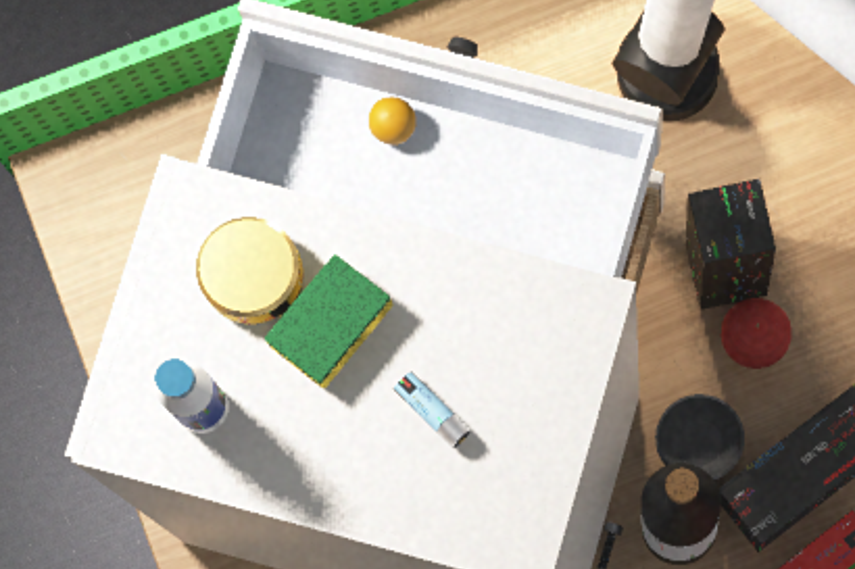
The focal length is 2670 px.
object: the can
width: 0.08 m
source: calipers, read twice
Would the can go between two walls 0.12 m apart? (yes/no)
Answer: Yes
